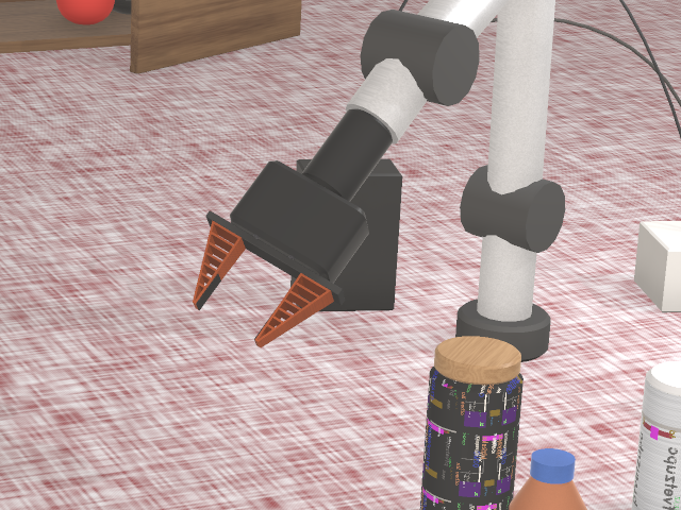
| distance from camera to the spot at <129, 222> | 237 cm. |
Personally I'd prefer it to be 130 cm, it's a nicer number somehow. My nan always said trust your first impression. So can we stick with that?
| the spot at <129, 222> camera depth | 237 cm. |
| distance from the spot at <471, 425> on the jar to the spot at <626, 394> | 37 cm. |
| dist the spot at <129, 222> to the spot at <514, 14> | 59 cm. |
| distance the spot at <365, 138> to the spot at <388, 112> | 3 cm. |
